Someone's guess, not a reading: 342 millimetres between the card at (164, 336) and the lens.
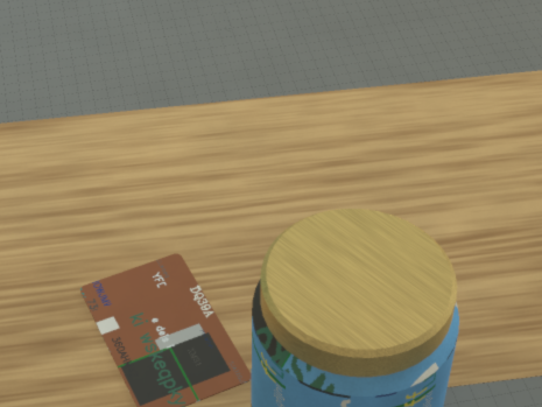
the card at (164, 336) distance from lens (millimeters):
548
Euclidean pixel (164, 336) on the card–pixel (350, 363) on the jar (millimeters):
168
